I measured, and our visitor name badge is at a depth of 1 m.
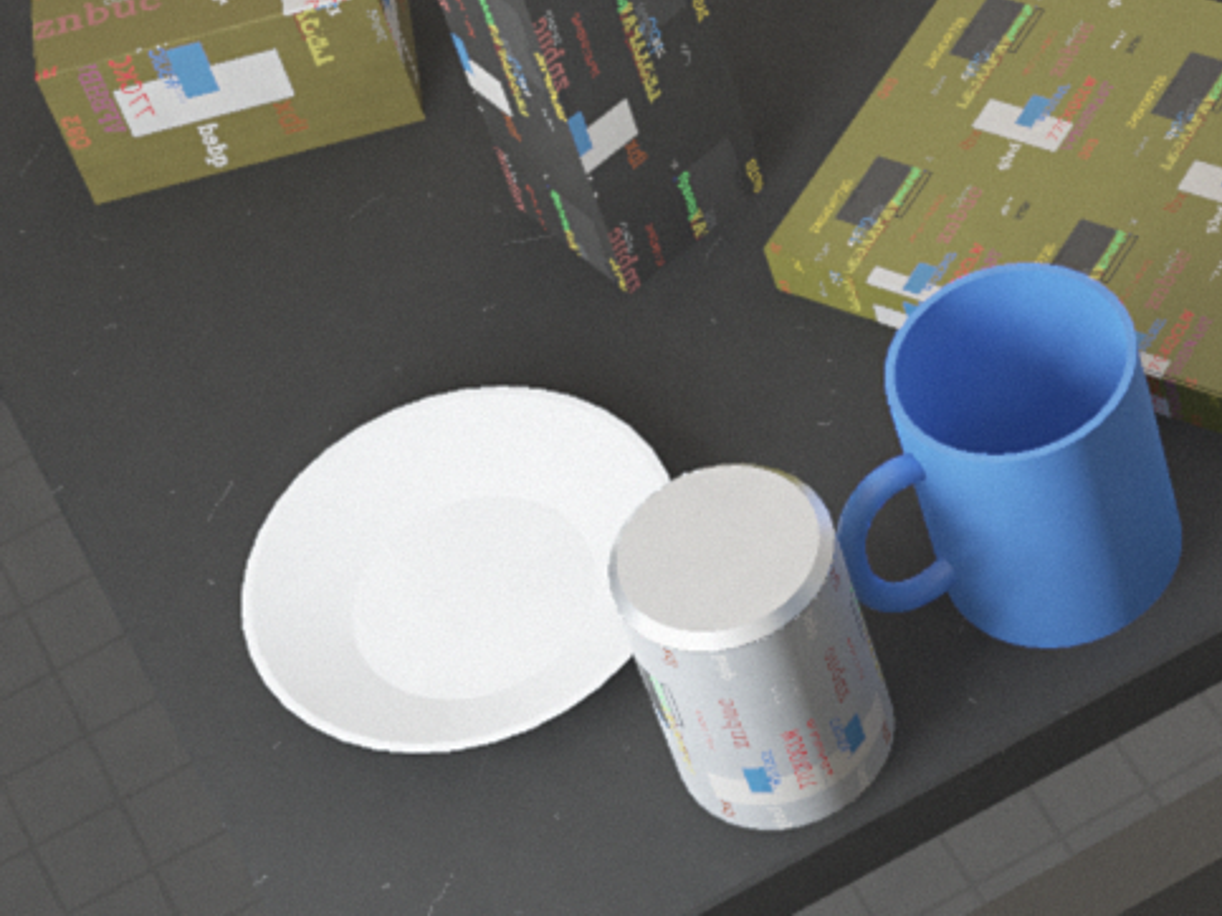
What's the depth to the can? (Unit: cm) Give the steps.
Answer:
Actual span ≈ 12.5 cm
Opposite edges: (693, 474), (809, 823)
Span in pixels = √((809 − 693)² + (823 − 474)²) = 368 px
Focal length ≈ 4840 px
Depth = focal length × actual span / span in pixels = 4840 × 12.5 / 368 = 164.4 cm
